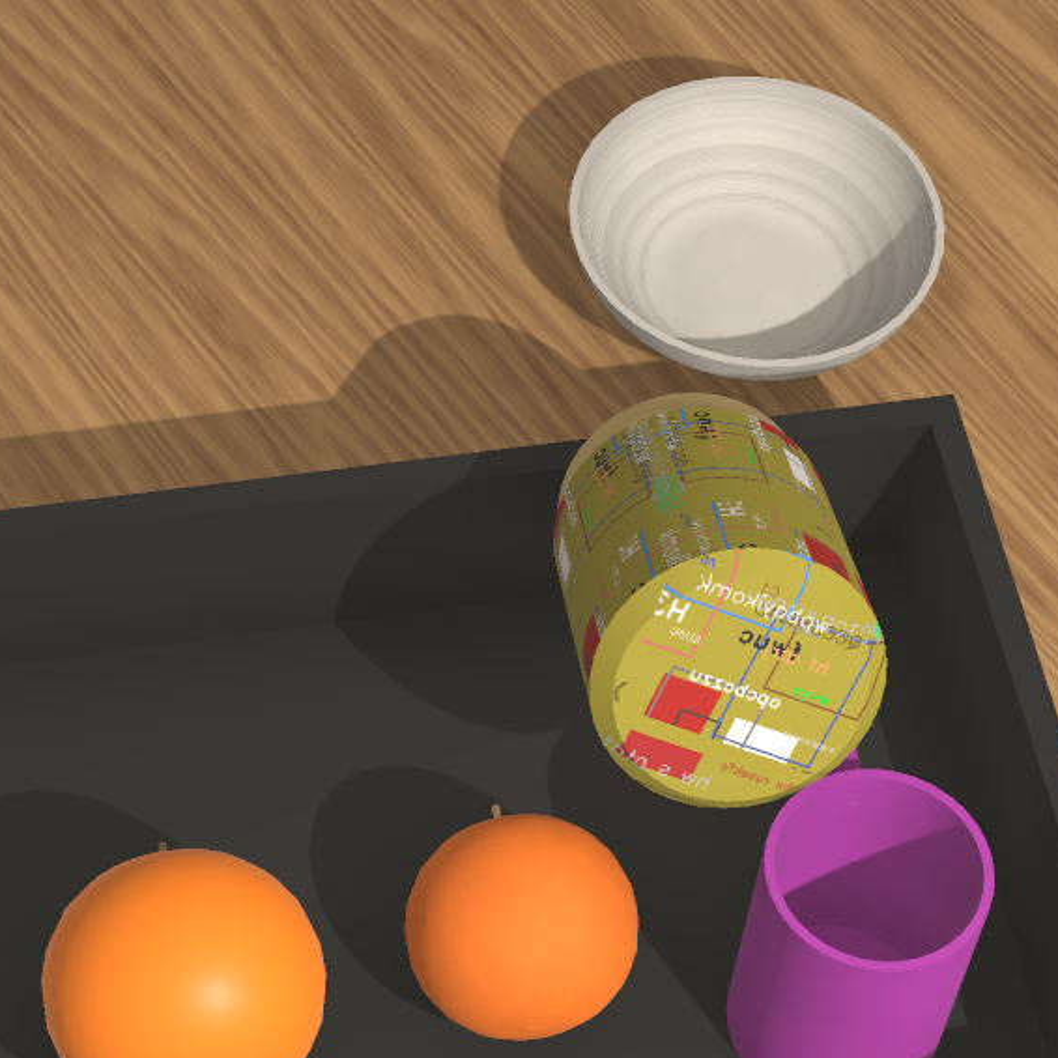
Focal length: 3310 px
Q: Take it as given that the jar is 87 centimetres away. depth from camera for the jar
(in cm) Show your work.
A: Depth ≈ 87.0 cm (your figure)
So the depth is 87.0 cm.
